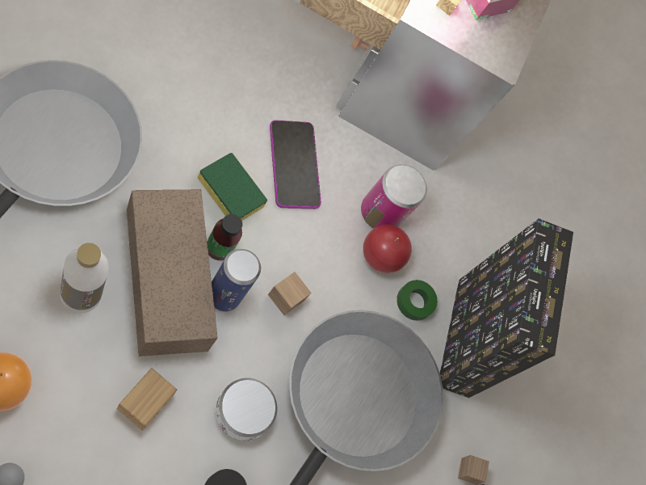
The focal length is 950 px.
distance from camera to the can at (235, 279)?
1.3 metres
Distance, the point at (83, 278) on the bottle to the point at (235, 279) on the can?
0.2 metres
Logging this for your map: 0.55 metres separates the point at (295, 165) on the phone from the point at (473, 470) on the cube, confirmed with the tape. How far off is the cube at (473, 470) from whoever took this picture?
1.41 metres
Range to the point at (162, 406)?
1.32 metres
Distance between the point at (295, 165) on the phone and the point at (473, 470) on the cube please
0.55 metres
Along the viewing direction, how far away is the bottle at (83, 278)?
1.24 metres
